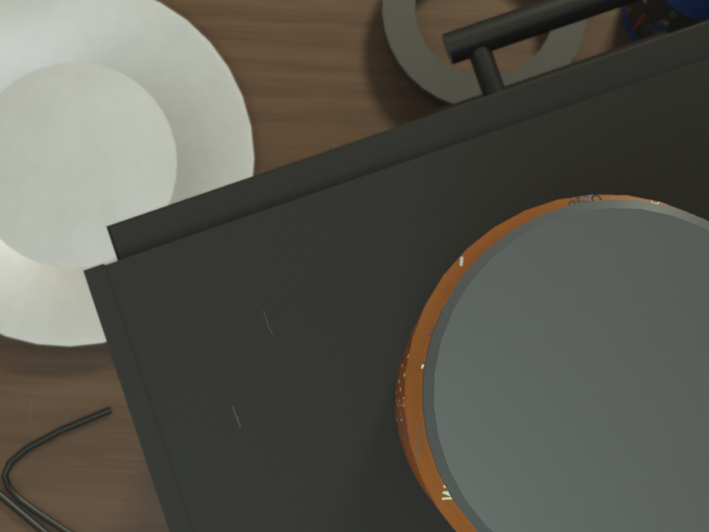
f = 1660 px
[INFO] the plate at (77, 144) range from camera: 92.1 cm.
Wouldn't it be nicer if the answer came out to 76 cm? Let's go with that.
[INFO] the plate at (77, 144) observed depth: 92.1 cm.
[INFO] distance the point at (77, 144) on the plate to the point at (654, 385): 63.7 cm.
